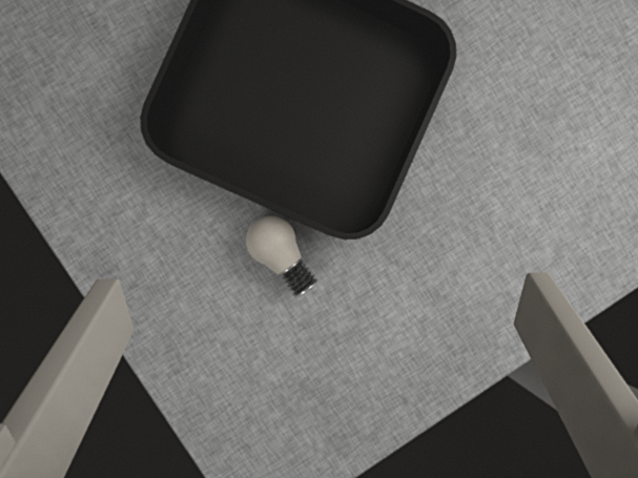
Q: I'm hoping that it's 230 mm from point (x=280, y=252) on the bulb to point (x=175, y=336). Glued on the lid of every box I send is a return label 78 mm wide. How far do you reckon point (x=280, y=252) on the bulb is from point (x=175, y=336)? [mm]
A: Close to 131 mm.
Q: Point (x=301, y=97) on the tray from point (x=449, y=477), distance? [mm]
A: approx 1120 mm
